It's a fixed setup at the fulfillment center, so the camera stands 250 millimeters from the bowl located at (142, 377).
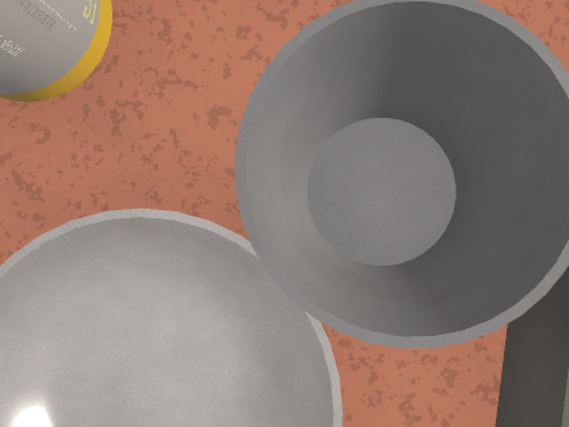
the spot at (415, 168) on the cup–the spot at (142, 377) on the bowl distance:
132 millimeters
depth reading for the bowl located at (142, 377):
250 millimeters
